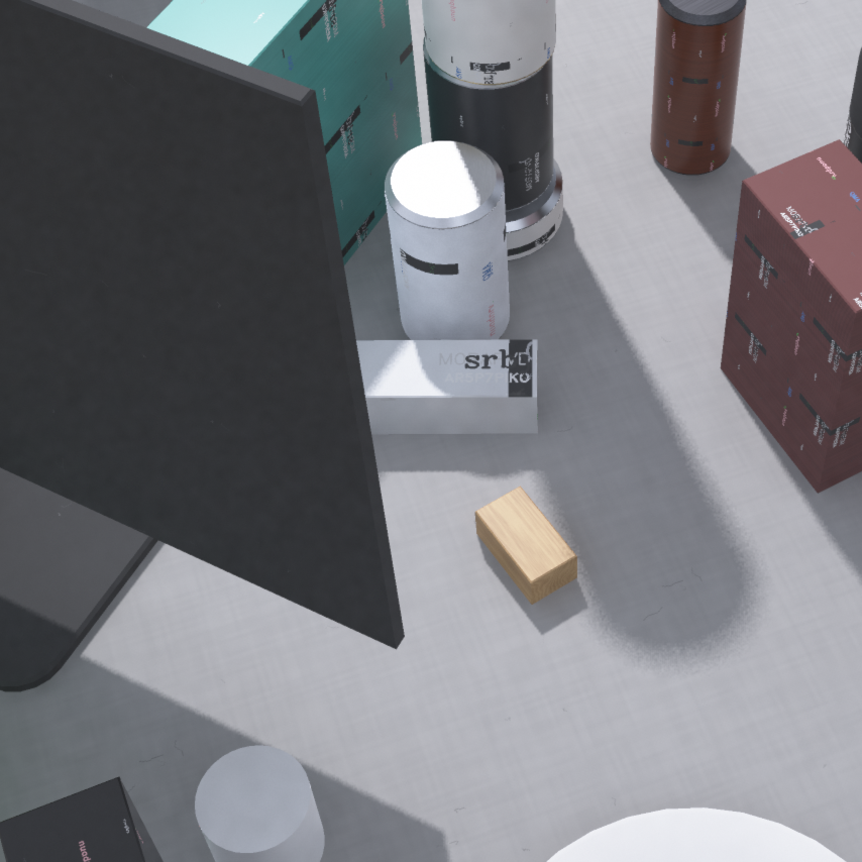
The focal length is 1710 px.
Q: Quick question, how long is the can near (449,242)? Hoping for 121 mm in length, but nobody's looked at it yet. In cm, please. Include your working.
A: Distance ~ 97.9 cm
Opposite edges: (442, 141), (451, 339)
Span in pixels = sqrt((451 - 442)**2 + (339 - 141)**2) = 198 px
Actual span = distance * span in pixels / focal length = 97.9 * 198 / 1710 = 11.3 cm
